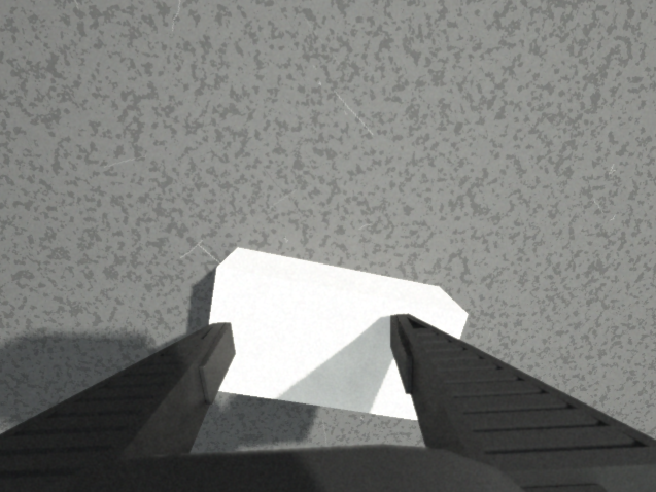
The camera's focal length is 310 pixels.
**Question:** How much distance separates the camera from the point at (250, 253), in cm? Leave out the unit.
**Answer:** 14

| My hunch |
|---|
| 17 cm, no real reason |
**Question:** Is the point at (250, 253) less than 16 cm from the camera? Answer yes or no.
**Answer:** Yes

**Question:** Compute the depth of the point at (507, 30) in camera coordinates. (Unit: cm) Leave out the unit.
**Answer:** 12

